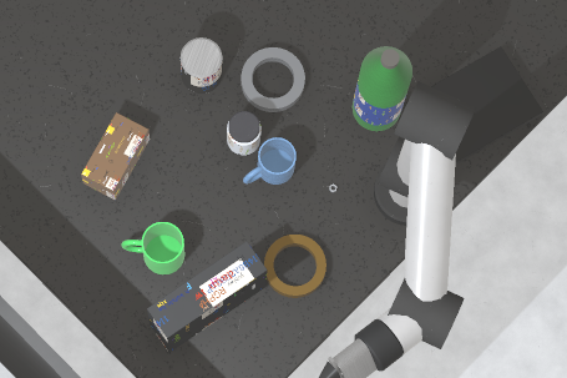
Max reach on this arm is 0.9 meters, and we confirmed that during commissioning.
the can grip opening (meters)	0.07
